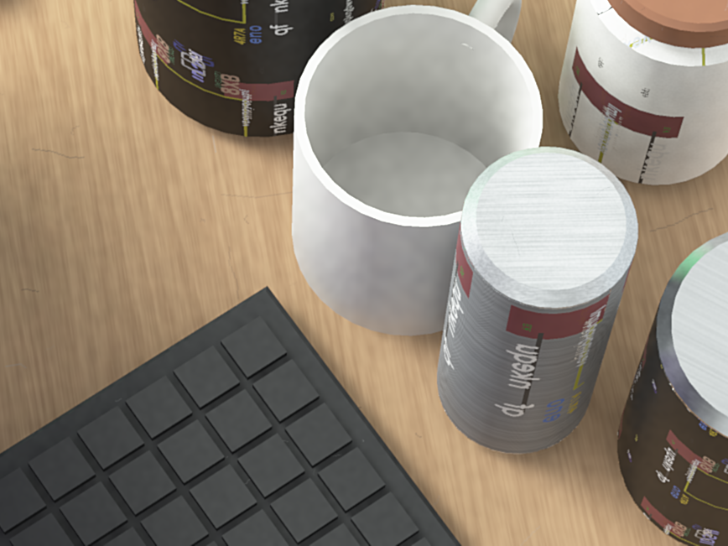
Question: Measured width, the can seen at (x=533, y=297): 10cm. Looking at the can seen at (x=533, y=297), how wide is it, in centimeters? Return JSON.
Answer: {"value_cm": 10}

